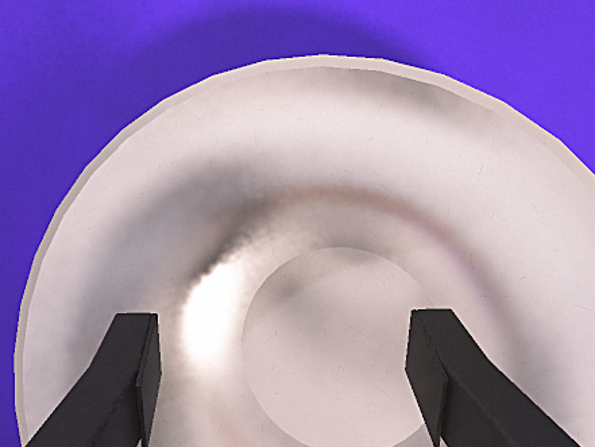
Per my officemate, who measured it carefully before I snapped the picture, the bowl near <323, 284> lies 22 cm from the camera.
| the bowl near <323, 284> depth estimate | 22 cm |
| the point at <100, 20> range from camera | 24 cm |
